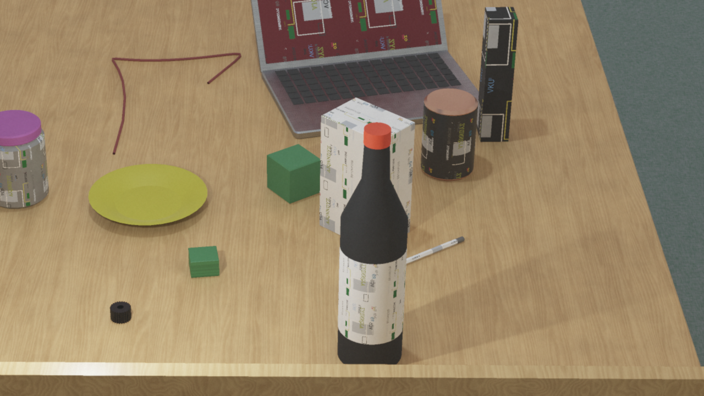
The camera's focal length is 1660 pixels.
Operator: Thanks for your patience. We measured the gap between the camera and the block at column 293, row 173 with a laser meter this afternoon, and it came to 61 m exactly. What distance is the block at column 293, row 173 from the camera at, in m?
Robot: Roughly 2.21 m. The 61 m figure must have the wrong number or unit.
